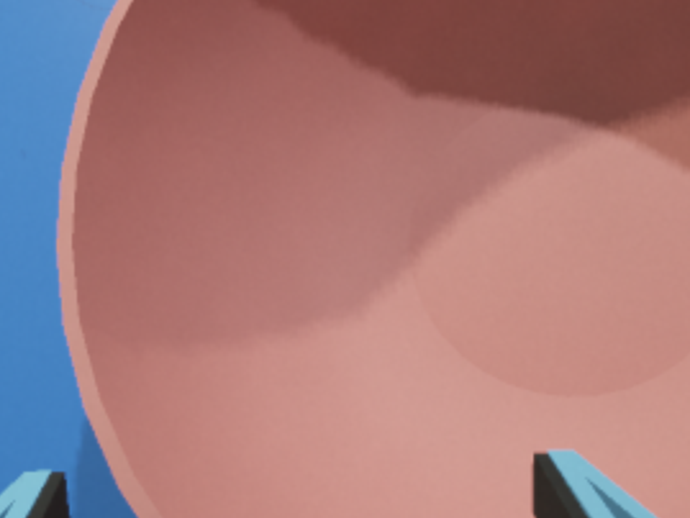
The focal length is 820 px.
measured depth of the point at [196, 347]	150 millimetres
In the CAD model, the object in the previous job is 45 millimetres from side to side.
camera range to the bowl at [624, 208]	164 millimetres
